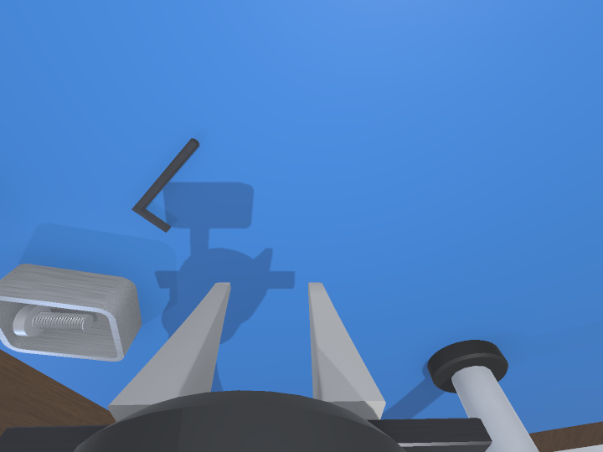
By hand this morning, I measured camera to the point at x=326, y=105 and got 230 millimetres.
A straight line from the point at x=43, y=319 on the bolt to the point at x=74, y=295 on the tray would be 82 millimetres long.
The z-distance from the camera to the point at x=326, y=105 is 230 millimetres.
